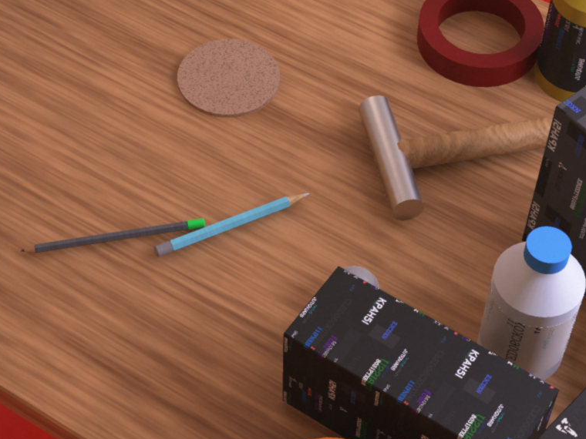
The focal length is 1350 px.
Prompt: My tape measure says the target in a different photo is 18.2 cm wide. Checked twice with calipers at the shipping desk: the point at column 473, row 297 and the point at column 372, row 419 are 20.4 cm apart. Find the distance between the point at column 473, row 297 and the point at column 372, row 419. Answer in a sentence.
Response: That's given as 20.4 cm.

